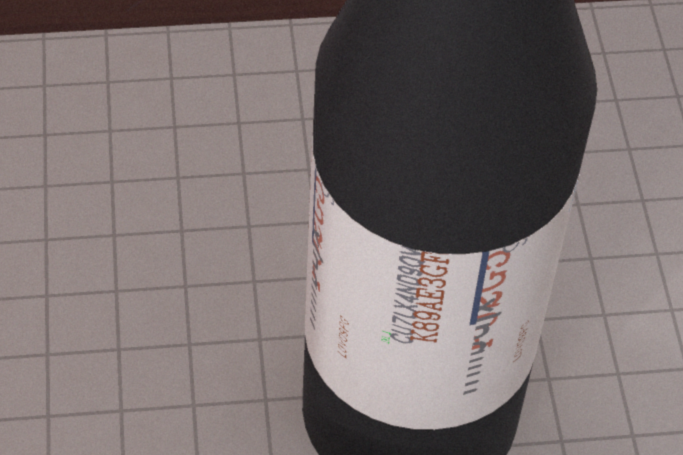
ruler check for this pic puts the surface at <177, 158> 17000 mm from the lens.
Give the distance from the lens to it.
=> It looks closer to 526 mm, so I'd double-check that 17000 mm.
